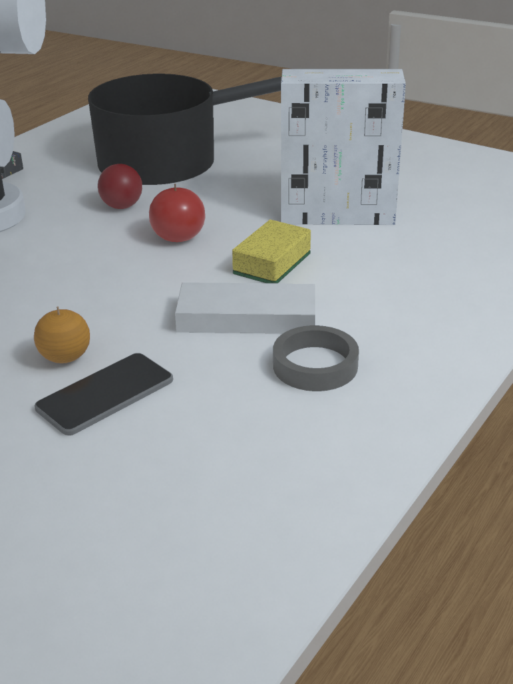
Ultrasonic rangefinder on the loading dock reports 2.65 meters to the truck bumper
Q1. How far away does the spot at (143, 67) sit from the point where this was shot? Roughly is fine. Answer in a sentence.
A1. The spot at (143, 67) sits 4.78 meters from the camera.

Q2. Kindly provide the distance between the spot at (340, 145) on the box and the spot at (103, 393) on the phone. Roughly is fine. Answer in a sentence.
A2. The direct distance between the spot at (340, 145) on the box and the spot at (103, 393) on the phone works out to 0.51 meters.

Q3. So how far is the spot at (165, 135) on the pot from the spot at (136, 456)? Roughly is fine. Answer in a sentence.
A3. The distance from the spot at (165, 135) on the pot to the spot at (136, 456) is 0.66 meters.

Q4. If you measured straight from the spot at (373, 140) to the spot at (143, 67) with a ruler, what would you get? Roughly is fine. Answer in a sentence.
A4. A string stretched from the spot at (373, 140) to the spot at (143, 67) would measure 3.72 meters.

